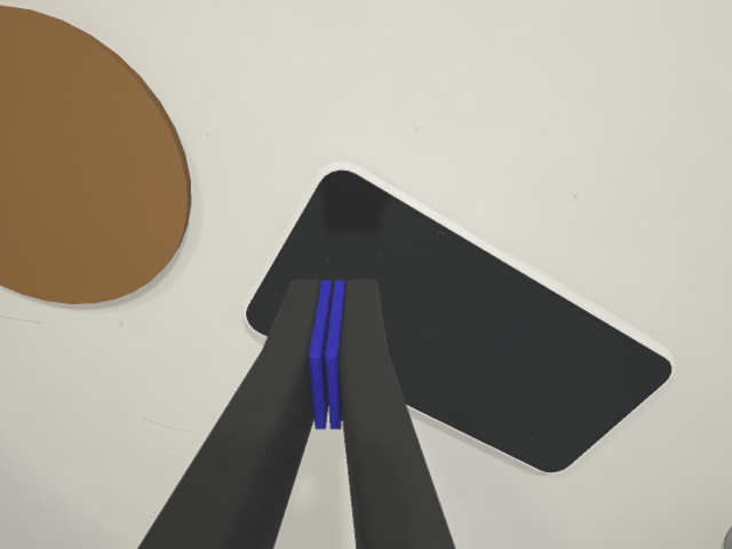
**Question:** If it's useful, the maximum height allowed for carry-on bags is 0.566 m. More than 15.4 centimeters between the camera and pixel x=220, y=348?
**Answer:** yep

